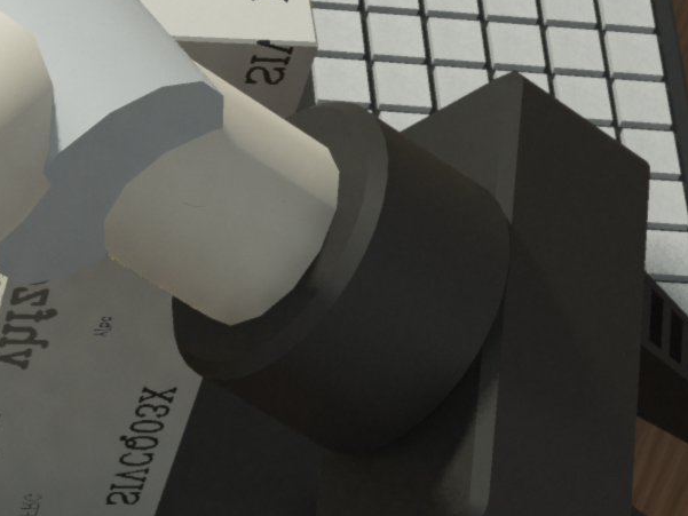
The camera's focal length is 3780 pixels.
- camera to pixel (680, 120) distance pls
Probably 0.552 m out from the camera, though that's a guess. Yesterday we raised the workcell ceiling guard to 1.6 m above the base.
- The camera is 1.158 m from pixel (680, 120).
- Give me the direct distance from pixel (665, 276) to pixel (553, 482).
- 0.311 m or so.
